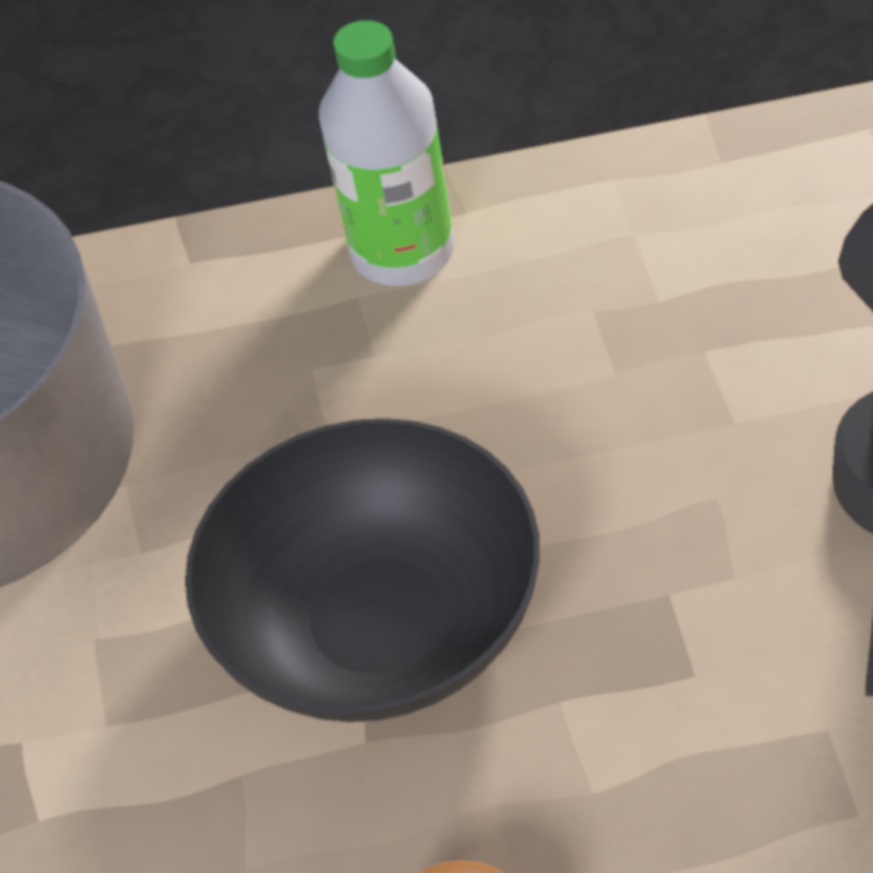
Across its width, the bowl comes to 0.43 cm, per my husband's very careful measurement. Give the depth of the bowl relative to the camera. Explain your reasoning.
0.43 cm can't be right, so I'll go by the picture.
Real span ≈ 17.0 cm
Edges: (186, 569), (538, 569)
Span in the image = 538 - 186 = 352 px
Focal length ≈ 1980 px
Depth = focal length · real span / span in the image = 1980 · 17.0 / 352 = 95.6 cm
